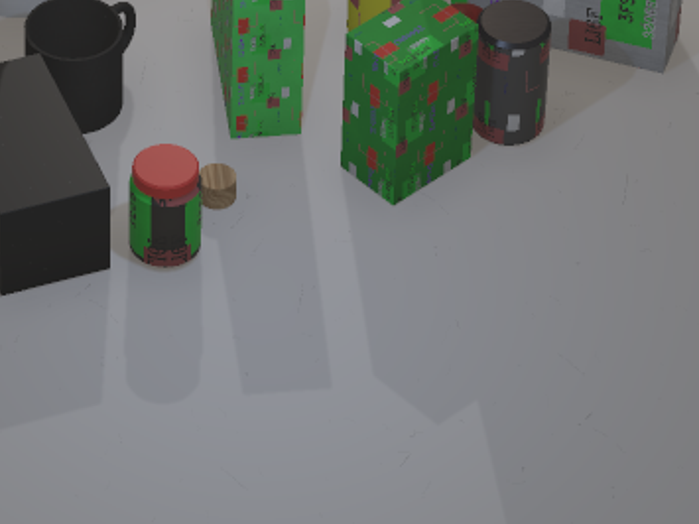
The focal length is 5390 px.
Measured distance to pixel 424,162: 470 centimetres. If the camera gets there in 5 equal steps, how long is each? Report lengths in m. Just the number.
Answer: 0.94
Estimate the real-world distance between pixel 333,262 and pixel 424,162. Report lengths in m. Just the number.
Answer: 0.13
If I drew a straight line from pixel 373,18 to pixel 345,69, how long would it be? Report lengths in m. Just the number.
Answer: 0.05
